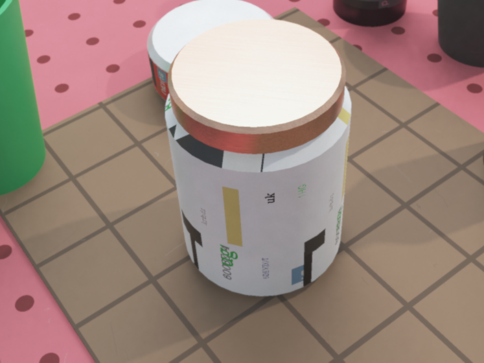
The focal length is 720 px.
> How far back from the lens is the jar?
Approx. 28 cm.
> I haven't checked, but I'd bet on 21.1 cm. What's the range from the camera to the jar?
Approx. 28 cm.
